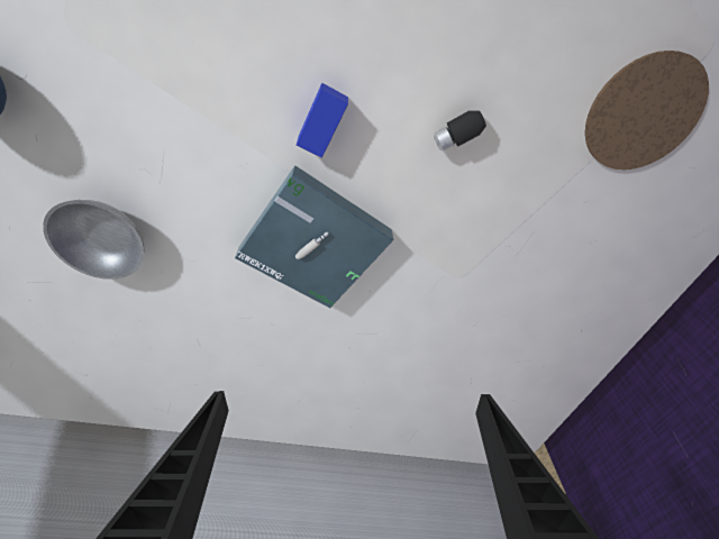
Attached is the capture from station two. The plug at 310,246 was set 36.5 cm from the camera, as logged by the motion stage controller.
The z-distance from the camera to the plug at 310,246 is 36.5 cm.
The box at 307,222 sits 35.9 cm from the camera.
